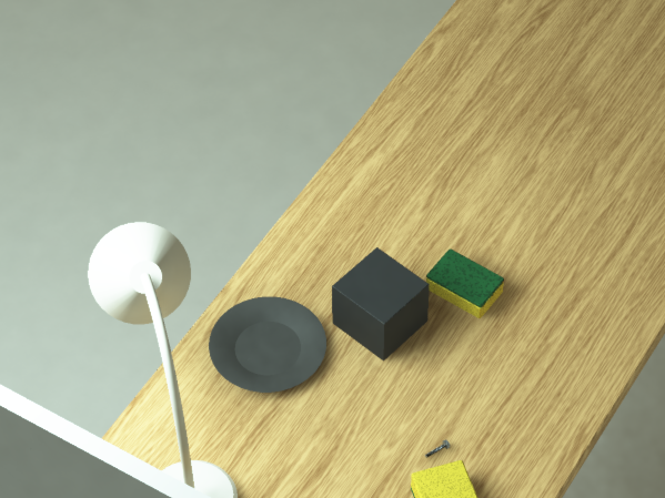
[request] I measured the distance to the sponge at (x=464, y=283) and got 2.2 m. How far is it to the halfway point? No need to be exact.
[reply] 1.1 m
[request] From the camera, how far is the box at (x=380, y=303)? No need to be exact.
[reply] roughly 2.1 m
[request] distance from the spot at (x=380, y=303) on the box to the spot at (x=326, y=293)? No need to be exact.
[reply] roughly 0.1 m
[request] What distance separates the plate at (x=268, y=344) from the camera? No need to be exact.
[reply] roughly 2.2 m
